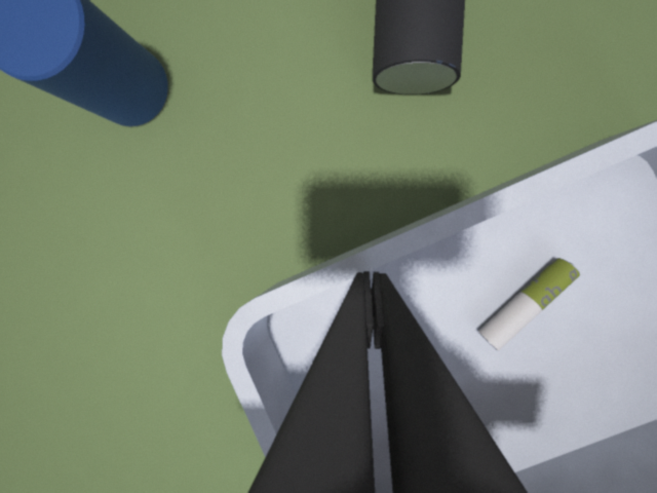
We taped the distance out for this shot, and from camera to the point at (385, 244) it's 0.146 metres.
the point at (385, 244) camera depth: 0.146 metres
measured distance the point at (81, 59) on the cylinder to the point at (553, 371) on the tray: 0.248 metres
